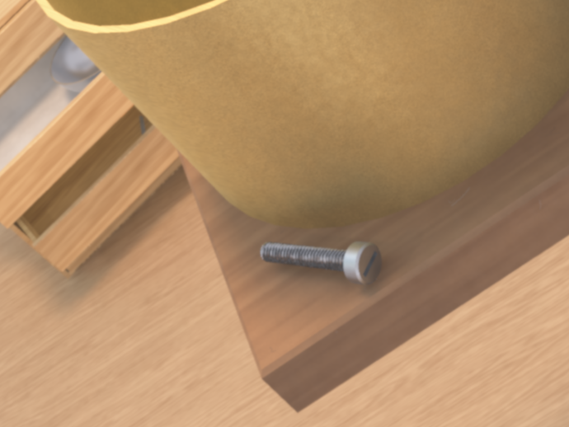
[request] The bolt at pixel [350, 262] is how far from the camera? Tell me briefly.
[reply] That's 415 millimeters.
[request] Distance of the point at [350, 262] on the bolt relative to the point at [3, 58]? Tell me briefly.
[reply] Roughly 1643 millimeters.
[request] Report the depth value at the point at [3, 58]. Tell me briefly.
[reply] 1960 millimeters.
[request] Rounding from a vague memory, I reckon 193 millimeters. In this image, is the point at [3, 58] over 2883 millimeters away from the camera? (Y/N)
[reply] N.
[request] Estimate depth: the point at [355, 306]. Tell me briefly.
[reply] Roughly 421 millimeters from the viewpoint.
